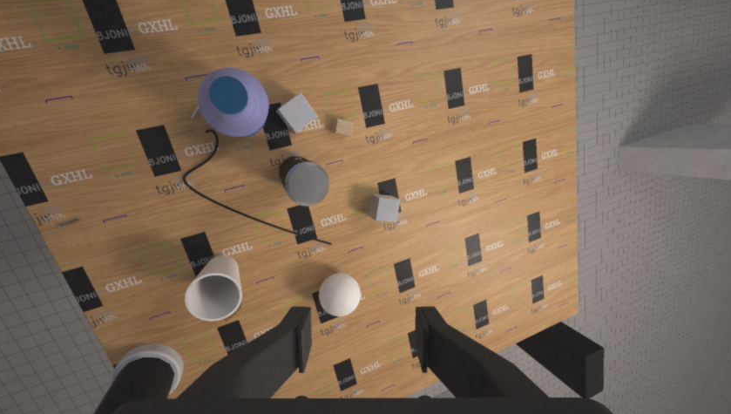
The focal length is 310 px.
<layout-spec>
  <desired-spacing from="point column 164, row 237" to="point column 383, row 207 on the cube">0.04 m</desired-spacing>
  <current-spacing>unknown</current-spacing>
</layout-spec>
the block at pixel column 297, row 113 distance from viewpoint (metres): 0.43
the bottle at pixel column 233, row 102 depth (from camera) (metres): 0.26
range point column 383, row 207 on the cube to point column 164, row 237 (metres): 0.33
